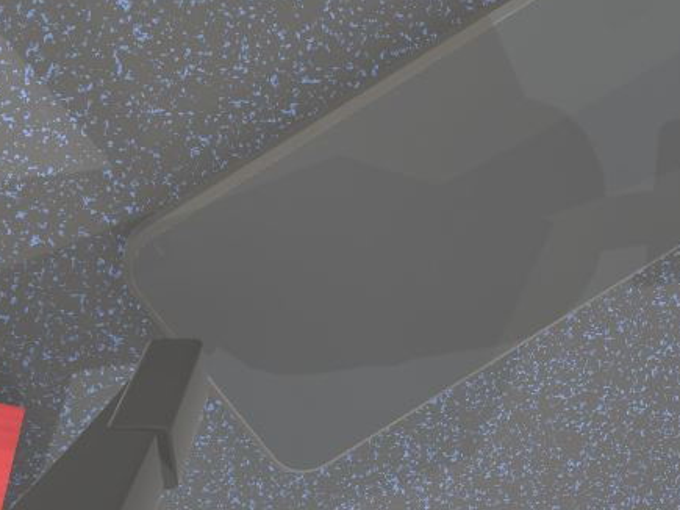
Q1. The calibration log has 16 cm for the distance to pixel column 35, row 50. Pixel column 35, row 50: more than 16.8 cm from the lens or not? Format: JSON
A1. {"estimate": false}

